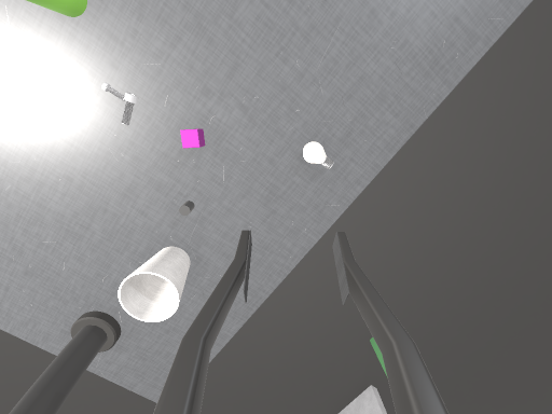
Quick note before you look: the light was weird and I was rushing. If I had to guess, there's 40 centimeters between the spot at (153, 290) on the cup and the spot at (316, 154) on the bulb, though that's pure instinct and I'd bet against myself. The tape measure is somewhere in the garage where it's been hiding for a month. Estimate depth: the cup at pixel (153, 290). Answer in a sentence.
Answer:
The camera is 46.5 centimeters from the cup at pixel (153, 290).
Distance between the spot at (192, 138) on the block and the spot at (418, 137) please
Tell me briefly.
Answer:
Around 127.8 centimeters, point to point.
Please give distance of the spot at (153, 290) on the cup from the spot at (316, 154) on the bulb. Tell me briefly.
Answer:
approx 36.9 centimeters
